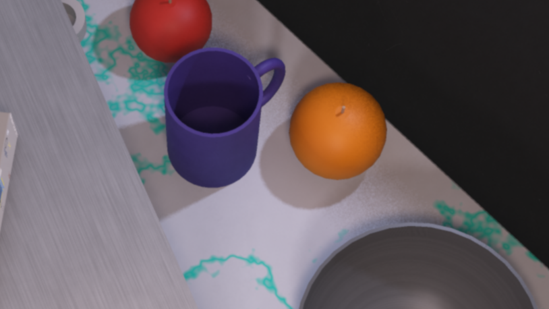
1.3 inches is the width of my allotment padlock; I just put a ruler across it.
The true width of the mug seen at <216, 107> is 3 inches.
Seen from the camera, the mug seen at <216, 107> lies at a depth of 45 inches.
